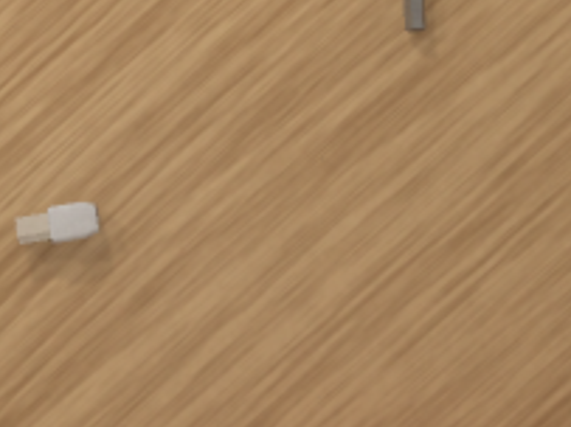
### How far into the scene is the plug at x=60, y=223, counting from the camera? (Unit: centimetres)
36 cm

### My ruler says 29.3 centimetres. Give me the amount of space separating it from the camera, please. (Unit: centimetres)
29.3 cm

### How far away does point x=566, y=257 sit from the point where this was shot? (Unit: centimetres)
31.4 cm

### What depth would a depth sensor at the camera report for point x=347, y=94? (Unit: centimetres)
31 cm

